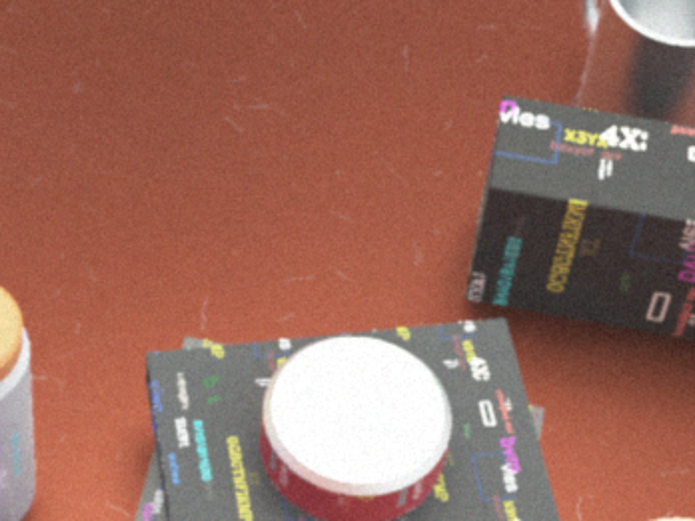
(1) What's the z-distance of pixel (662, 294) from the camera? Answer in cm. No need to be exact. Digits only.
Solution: 114
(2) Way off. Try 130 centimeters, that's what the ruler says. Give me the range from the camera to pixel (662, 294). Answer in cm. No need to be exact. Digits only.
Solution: 130
